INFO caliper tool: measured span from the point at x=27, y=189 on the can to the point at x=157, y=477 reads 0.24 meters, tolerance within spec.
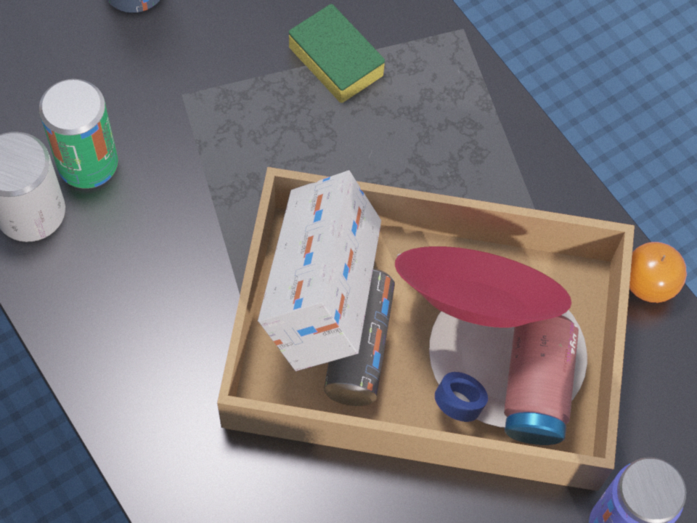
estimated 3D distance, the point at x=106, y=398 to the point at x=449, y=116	0.38 meters
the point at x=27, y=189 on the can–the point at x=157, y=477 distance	0.24 meters
